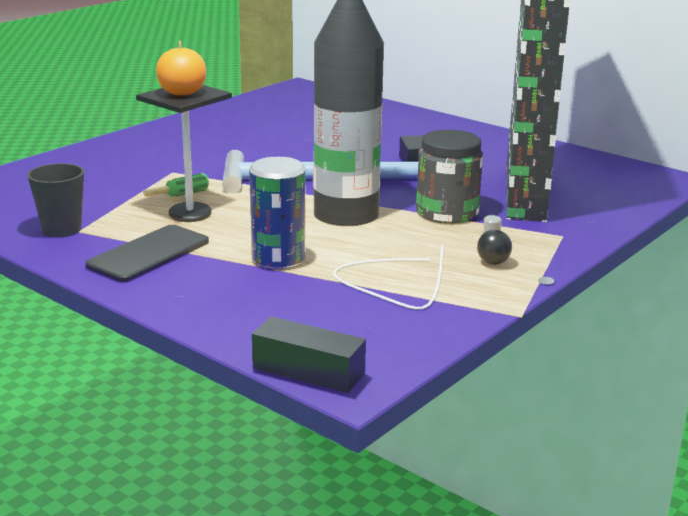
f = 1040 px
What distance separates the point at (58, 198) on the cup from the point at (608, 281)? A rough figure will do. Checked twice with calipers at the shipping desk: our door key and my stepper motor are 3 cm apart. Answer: 91 cm.
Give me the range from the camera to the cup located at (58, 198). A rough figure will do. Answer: 128 cm.
